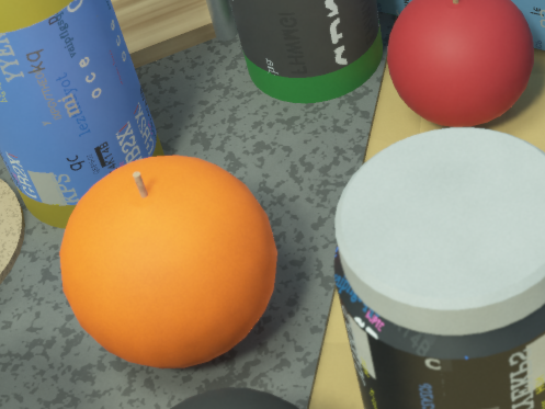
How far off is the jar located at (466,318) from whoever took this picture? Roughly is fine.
0.31 m
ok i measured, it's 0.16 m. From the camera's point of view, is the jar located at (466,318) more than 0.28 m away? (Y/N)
N
